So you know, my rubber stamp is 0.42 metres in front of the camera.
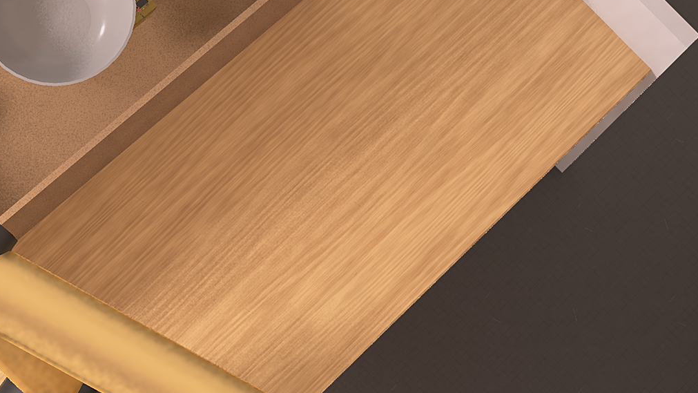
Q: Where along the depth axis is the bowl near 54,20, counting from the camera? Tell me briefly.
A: Roughly 2.69 metres.
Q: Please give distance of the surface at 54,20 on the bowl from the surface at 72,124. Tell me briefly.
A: Roughly 0.15 metres in a straight line.
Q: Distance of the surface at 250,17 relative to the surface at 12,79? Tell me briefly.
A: About 0.3 metres apart.
